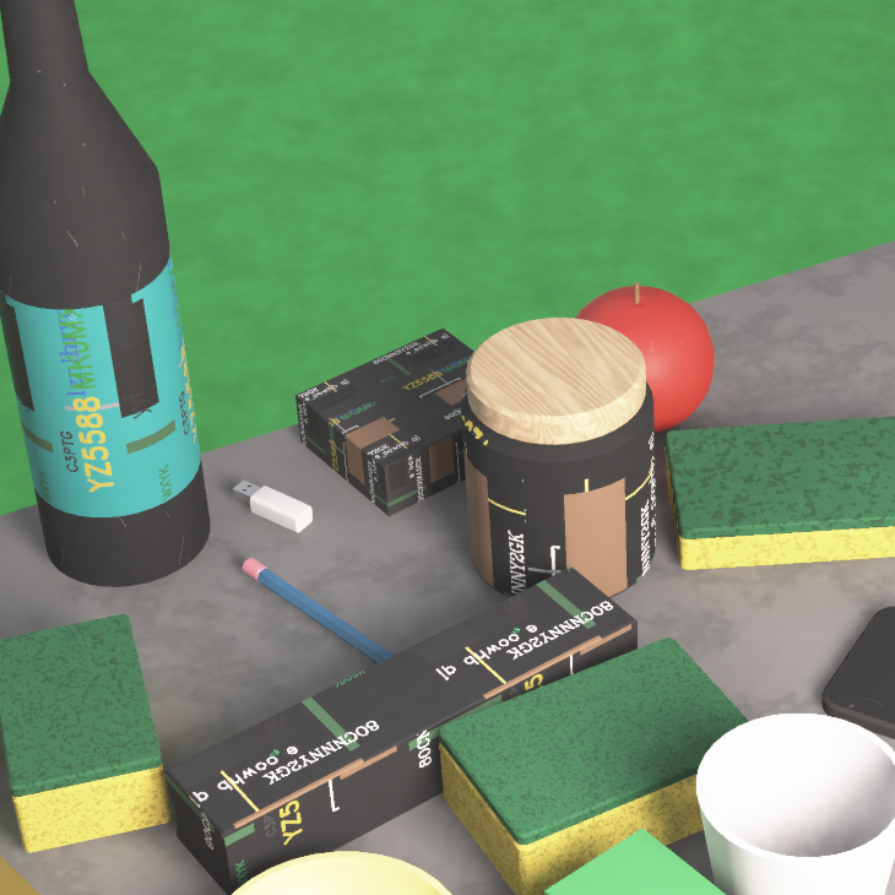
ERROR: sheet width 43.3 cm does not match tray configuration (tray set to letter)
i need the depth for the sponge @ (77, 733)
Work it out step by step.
Physical size ≈ 5.9 cm
Edges: (4, 748), (151, 716)
Size in pixels = √((151 - 4)² + (748 - 716)²) = 150 px
Focal length ≈ 2580 px
Distance = focal length · physical size / size in pixels = 2580 · 5.9 / 150 = 101.5 cm
